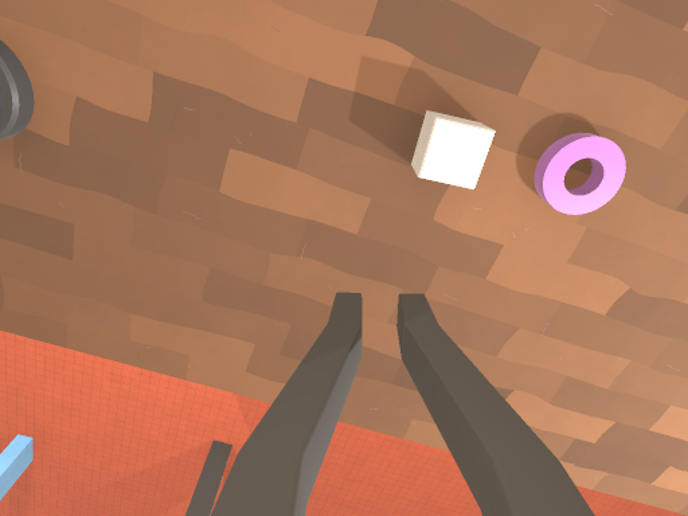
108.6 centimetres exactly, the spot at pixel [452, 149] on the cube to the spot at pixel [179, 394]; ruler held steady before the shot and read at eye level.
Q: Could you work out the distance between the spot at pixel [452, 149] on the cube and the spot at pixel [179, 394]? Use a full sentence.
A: The spot at pixel [452, 149] on the cube and the spot at pixel [179, 394] are 108.6 centimetres apart.
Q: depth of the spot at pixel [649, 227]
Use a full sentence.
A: The spot at pixel [649, 227] has a depth from the camera of 29.7 centimetres.
